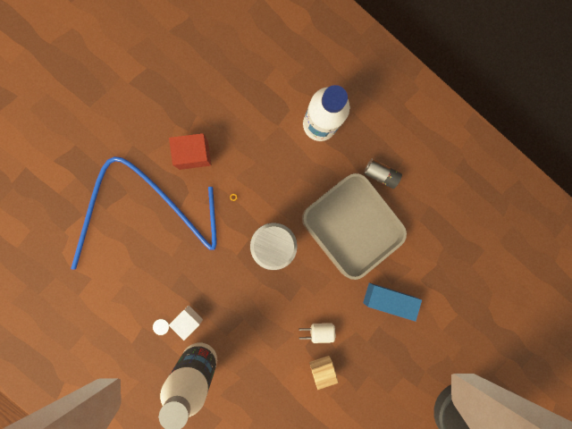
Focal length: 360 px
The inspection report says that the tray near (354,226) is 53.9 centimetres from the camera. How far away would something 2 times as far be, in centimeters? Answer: 107.8 centimetres.
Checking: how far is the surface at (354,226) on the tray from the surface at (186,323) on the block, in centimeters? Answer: 27.8 centimetres.
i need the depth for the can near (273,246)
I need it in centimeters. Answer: 40 centimetres.
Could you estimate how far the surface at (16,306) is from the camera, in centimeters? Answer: 50.7 centimetres.
